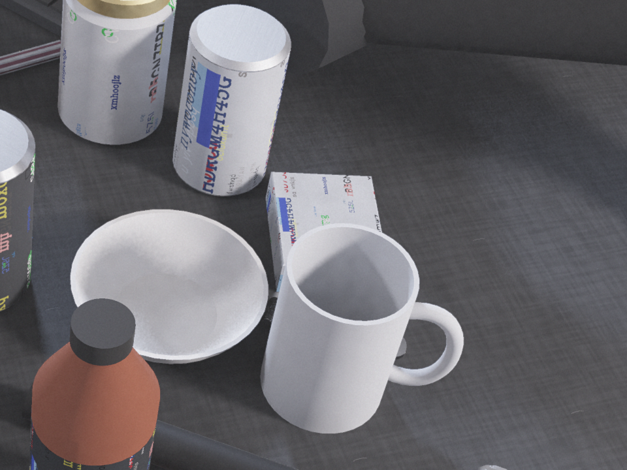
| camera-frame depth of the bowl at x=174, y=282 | 89.6 centimetres |
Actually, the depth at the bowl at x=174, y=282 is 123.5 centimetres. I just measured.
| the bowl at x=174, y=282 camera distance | 123.5 centimetres |
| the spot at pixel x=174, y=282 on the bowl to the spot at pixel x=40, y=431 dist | 32.5 centimetres |
